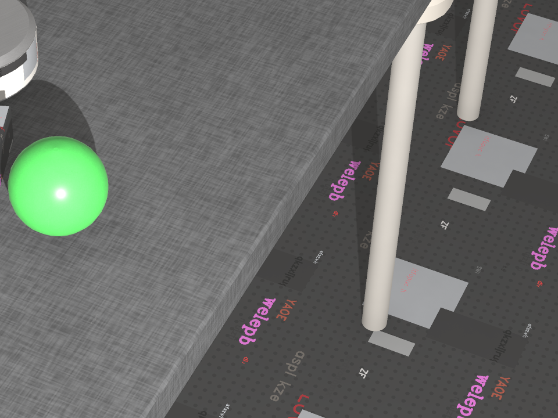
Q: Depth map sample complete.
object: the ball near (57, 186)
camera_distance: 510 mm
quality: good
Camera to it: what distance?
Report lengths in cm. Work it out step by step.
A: Distance from the camera = 51.0 cm (from the question)
There's nothing to calculate: the depth is 51.0 cm.
